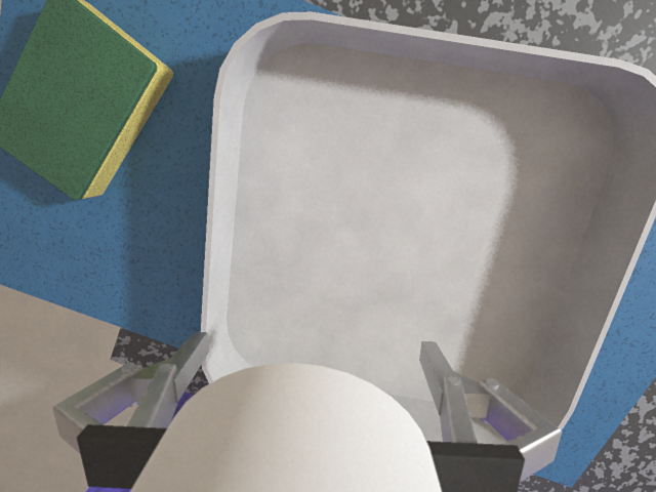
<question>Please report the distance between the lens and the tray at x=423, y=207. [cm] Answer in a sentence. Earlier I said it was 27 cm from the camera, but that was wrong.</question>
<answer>The depth is 26 centimetres.</answer>
